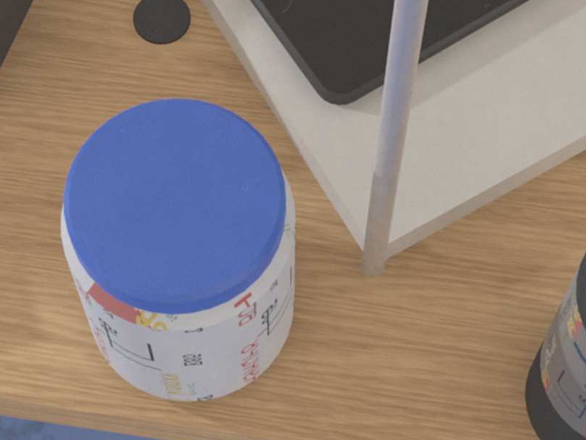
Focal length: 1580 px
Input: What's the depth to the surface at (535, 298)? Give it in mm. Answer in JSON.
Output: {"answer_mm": 624}
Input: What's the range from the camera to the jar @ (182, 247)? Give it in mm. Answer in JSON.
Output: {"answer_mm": 513}
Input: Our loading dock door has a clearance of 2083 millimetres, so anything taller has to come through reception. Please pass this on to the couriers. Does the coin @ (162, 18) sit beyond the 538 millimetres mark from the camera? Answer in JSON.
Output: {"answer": true}
